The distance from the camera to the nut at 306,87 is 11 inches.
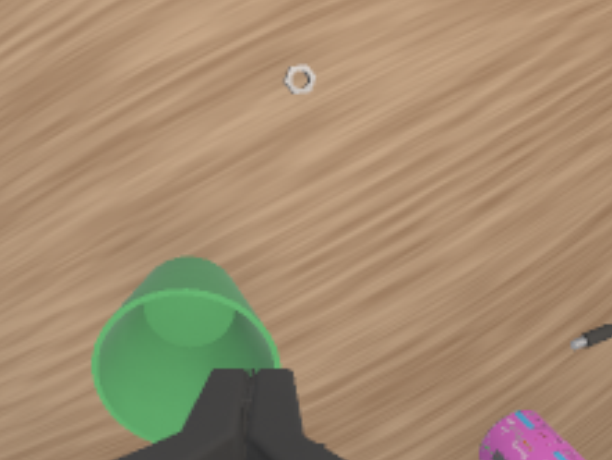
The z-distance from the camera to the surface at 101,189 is 11 inches.
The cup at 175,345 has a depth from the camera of 12.2 inches.
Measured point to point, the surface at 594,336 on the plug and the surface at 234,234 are 12.2 inches apart.
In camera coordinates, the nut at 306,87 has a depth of 11 inches.
